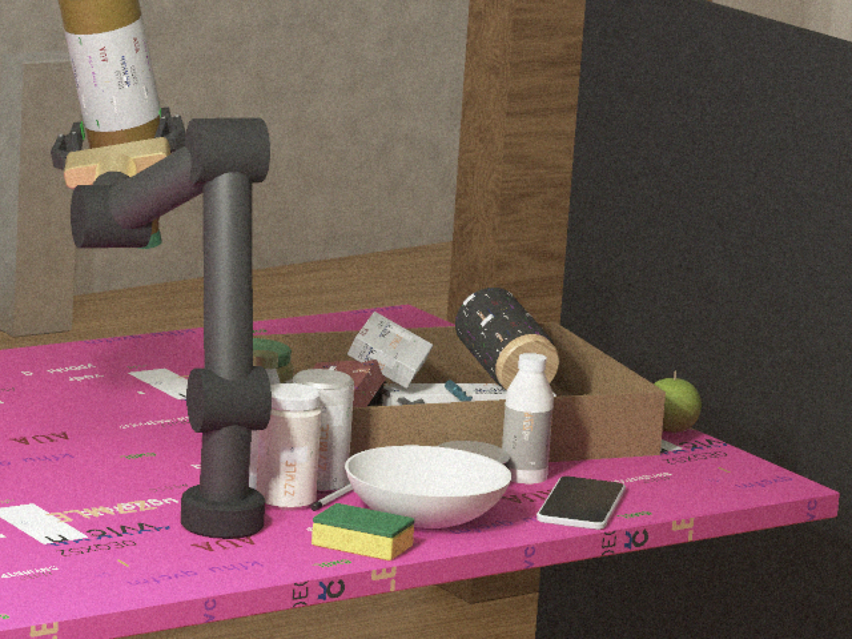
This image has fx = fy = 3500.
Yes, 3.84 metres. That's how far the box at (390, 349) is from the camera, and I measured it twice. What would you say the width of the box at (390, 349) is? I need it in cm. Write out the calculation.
Distance from the camera = 384.0 cm (from the question)
Endpoints: (360, 332), (420, 367)
Apparent span = √((420 - 360)² + (367 - 332)²) = 69 px
Real span = distance from the camera · apparent span / focal length = 384.0 · 69 / 3500 = 7.6 cm
